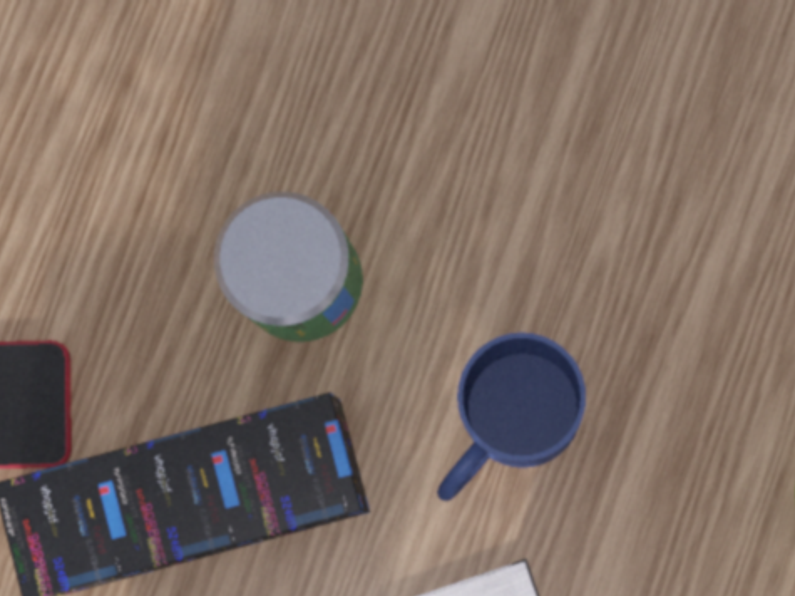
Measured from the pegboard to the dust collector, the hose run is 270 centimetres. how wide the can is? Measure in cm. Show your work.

Distance from the camera: about 121.4 cm
Edge pixels: (243, 313), (335, 220)
Span in pixels = sqrt((335 - 243)^2 + (313 - 220)^2) = 131 px
Focal length: about 2220 px
Actual span = distance from the camera * span in pixels / focal length = 121.4 * 131 / 2220 = 7.2 cm
